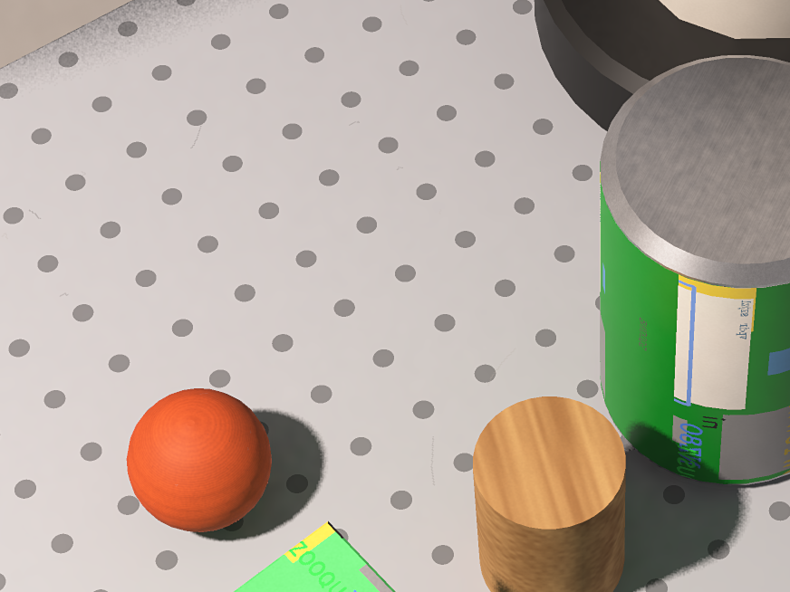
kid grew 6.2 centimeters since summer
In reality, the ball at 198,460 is 3.9 centimeters wide.
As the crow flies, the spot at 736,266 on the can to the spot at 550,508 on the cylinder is 8.3 centimeters.
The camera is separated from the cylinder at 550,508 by 76.3 centimeters.
